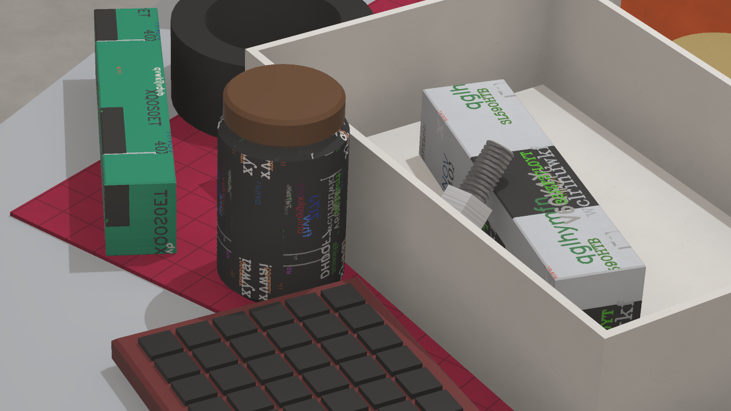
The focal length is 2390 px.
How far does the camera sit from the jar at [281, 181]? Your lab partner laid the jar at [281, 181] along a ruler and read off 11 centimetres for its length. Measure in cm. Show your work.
Real span = 11.0 cm (as stated)
Edge pixels: (280, 295), (285, 64)
Span in pixels = sqrt((285 - 280)^2 + (295 - 64)^2) = 231 px
Depth = focal length * real span / span in pixels = 2390 * 11.0 / 231 = 113.8 cm
